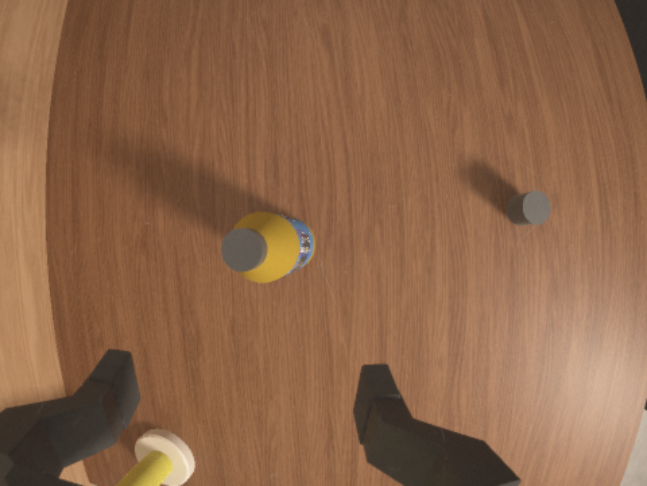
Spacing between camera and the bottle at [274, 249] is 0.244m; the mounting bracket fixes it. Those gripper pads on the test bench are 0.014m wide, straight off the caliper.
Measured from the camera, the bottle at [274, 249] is 0.244m away.
